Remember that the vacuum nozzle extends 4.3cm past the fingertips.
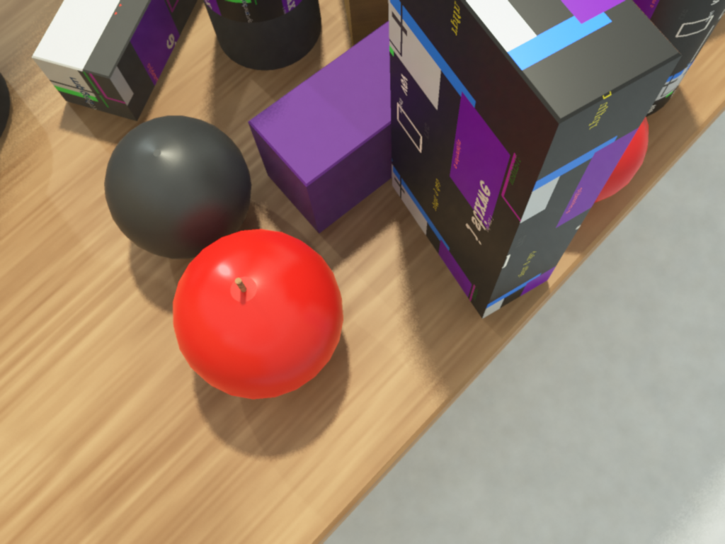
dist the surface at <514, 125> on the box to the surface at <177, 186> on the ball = 15.9cm
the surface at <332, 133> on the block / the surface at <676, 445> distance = 107.2cm
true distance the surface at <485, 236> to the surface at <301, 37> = 17.5cm
